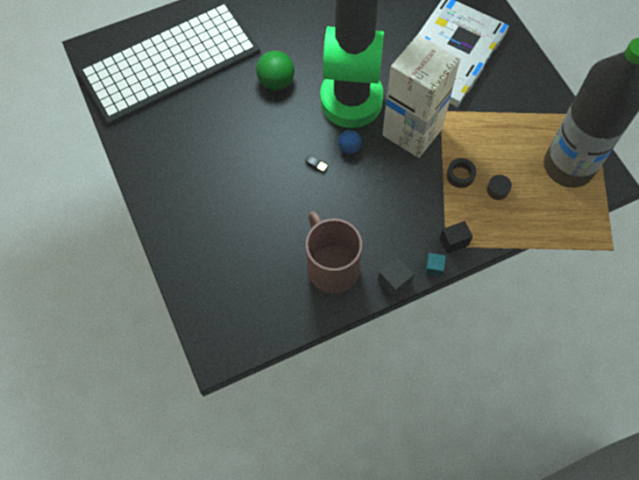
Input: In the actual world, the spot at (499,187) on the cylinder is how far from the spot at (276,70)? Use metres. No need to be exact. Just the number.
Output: 0.42
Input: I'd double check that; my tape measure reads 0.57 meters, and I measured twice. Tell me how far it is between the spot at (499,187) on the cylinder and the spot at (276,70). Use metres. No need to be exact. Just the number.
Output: 0.57
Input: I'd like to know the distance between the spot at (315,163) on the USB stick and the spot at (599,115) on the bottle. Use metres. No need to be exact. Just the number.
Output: 0.61
